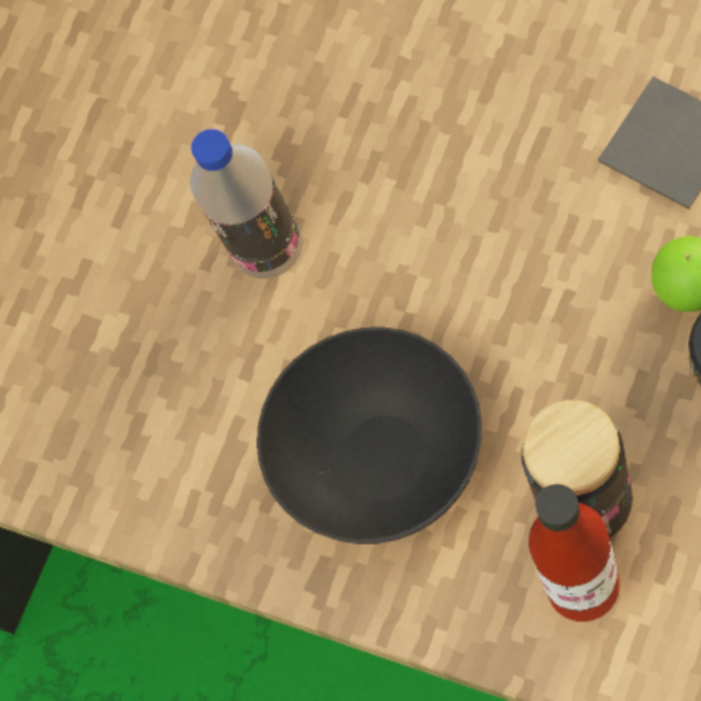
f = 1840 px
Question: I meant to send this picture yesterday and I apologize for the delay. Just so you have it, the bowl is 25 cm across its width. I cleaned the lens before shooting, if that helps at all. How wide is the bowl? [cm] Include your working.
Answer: Physical size = 25.0 cm, as given
So the width is 25.0 cm.
